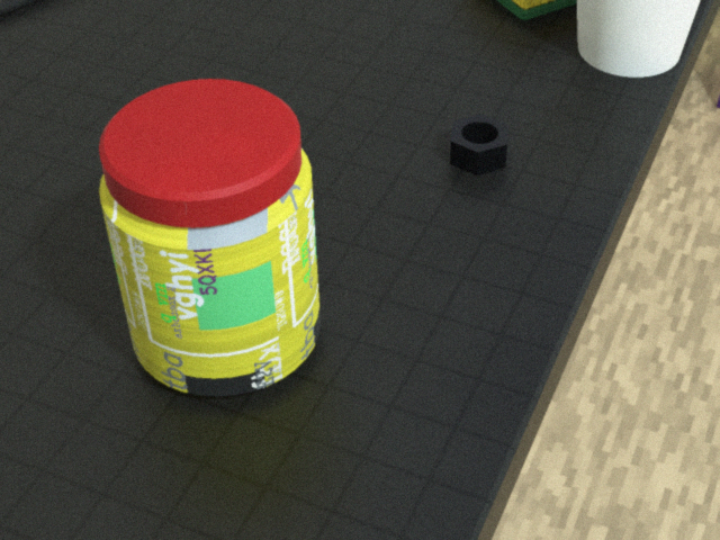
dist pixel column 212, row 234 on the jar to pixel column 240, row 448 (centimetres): 8.5
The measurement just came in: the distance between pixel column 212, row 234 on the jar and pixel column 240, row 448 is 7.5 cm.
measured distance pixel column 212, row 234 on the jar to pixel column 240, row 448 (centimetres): 7.5
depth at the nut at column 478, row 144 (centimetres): 45.8
